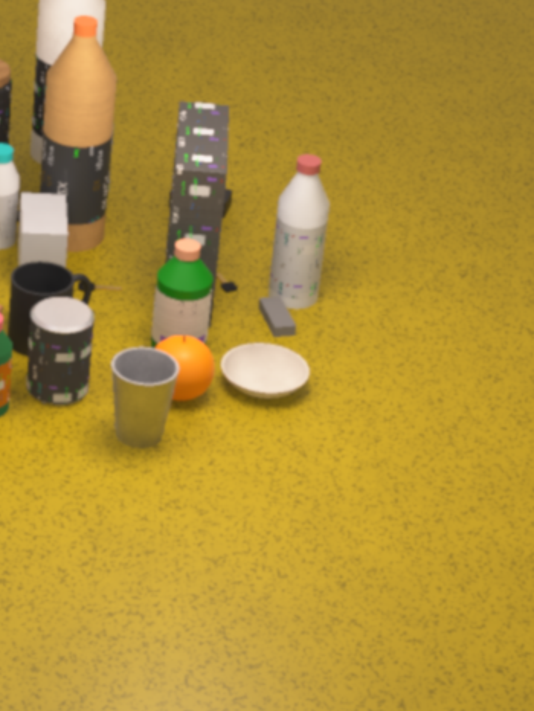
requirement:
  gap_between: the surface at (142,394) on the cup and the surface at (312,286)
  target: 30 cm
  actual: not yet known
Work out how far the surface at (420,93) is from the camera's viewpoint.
approx. 385 cm
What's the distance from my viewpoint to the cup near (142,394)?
approx. 298 cm
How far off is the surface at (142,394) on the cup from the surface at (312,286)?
approx. 41 cm
